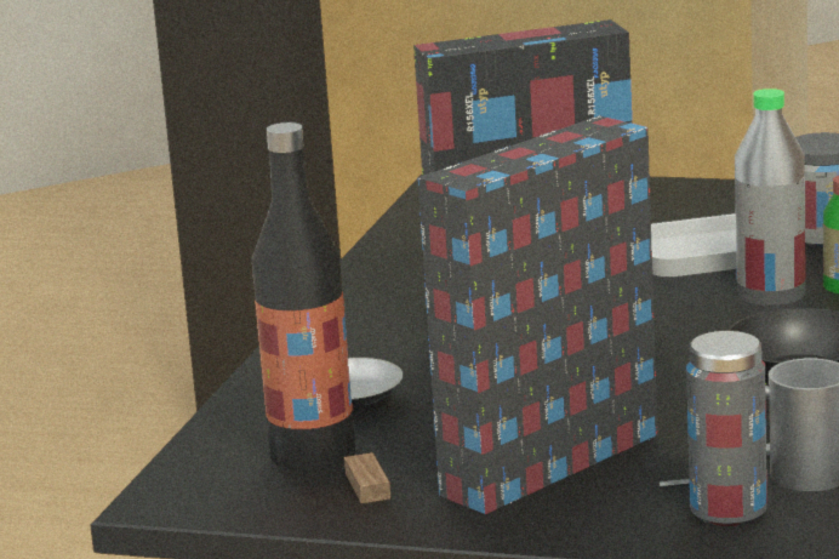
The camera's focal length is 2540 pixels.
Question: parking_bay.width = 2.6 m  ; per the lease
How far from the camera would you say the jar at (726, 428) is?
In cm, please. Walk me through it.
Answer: Actual size ≈ 6.2 cm
Edge pixels: (688, 429), (765, 427)
Apparent size = √((765 - 688)² + (429 - 427)²) = 77 px
Depth = focal length · actual size / apparent size = 2540 · 6.2 / 77 = 204.5 cm
